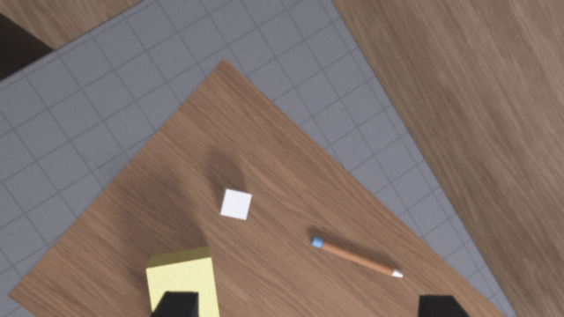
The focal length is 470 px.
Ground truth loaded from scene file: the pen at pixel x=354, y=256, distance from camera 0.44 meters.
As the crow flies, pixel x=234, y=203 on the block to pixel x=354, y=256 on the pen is 0.126 meters.
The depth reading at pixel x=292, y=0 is 0.432 meters.
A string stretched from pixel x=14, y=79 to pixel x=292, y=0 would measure 0.249 meters.
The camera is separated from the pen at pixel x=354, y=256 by 0.44 meters.
